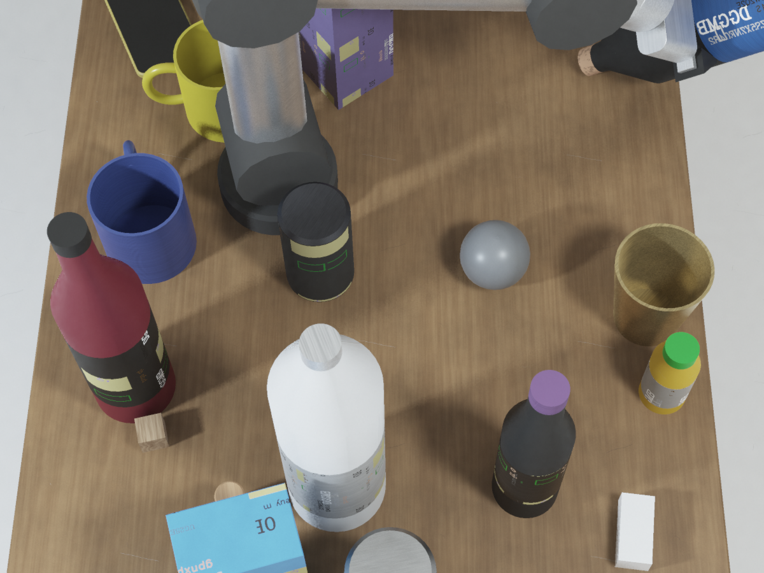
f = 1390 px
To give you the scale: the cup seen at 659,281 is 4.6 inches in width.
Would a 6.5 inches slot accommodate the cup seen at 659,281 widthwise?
yes
